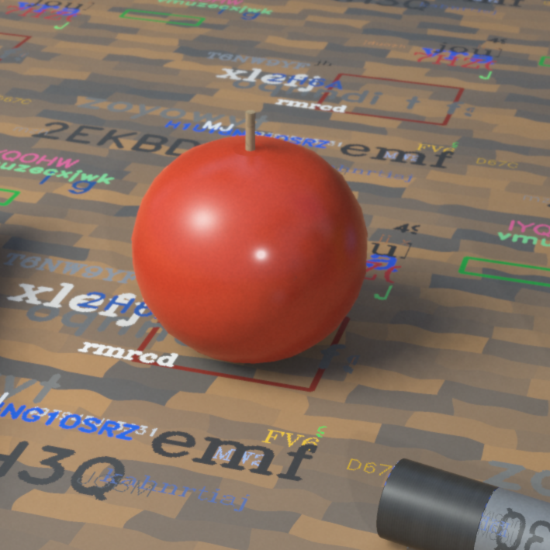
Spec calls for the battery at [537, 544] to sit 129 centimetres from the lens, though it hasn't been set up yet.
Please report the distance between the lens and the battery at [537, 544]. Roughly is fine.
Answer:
29 centimetres.
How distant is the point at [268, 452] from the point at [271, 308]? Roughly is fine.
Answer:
4 centimetres.
